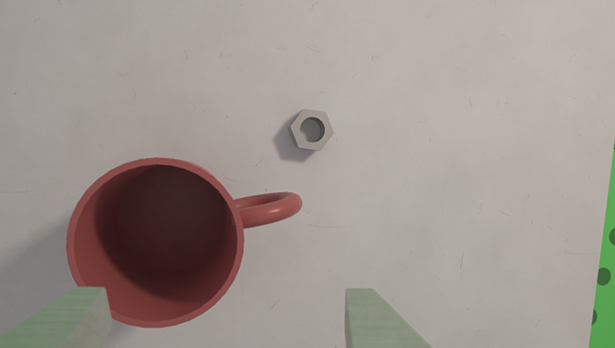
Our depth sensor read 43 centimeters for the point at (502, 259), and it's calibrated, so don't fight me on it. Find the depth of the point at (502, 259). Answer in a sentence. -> Seen from the camera, the point at (502, 259) lies at a depth of 43 centimeters.
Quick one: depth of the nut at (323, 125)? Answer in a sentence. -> Seen from the camera, the nut at (323, 125) lies at a depth of 38.2 centimeters.
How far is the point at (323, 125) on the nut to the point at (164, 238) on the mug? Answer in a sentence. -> The point at (323, 125) on the nut and the point at (164, 238) on the mug are 14.5 centimeters apart.
